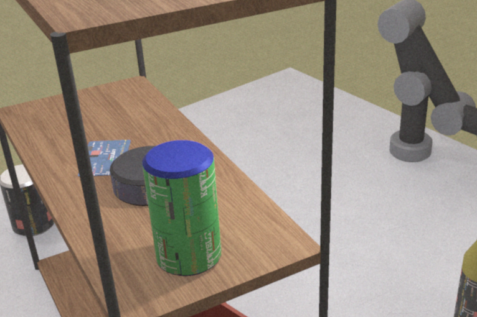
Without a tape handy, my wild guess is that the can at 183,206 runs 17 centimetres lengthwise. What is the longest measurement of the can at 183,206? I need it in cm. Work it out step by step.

Depth ≈ 67.0 cm
Endpoints: (175, 141), (194, 275)
Apparent span = √((194 − 175)² + (275 − 141)²) = 135 px
Focal length ≈ 690 px
Physical span = depth × apparent span ÷ focal length = 67.0 × 135 ÷ 690 = 13.1 cm
